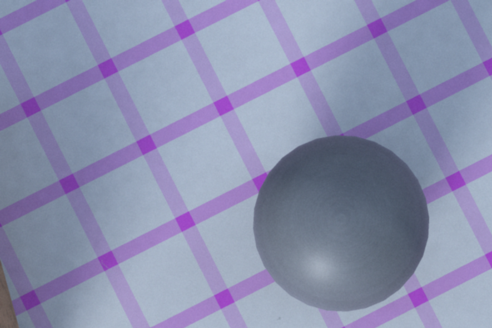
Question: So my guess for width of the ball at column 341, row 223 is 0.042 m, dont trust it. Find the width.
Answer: approximately 0.056 m

